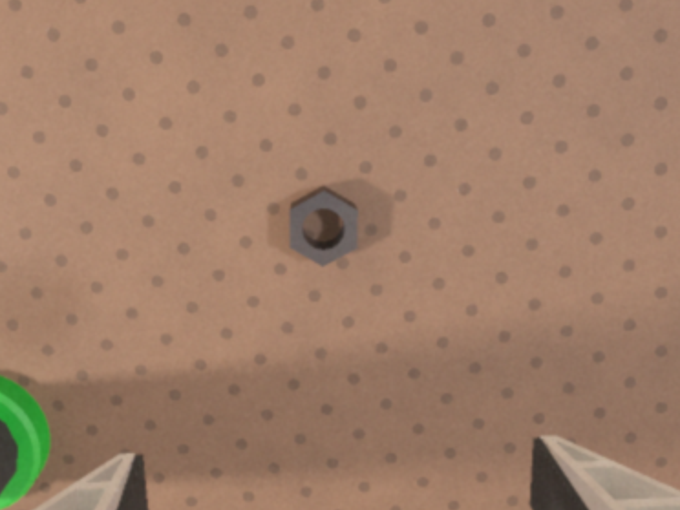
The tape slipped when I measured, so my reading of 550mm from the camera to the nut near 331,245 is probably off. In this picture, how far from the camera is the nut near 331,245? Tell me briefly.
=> The distance between the lens and the nut near 331,245 is 399mm.
